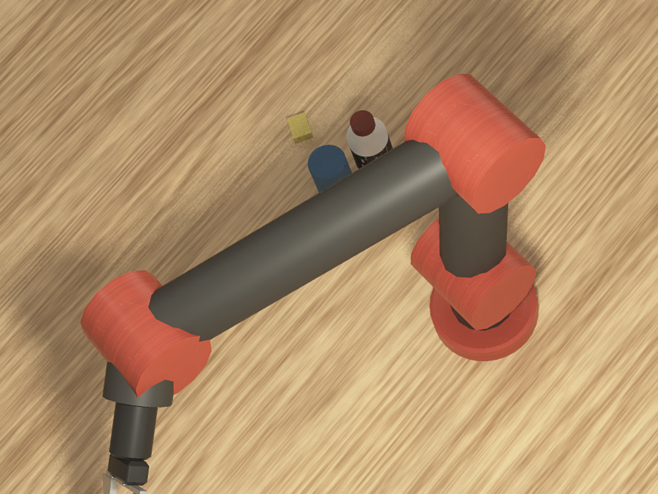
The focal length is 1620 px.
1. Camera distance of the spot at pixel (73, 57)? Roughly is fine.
Around 2.3 m.
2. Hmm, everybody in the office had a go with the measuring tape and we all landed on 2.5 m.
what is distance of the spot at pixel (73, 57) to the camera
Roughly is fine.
You said it's 2.5 m.
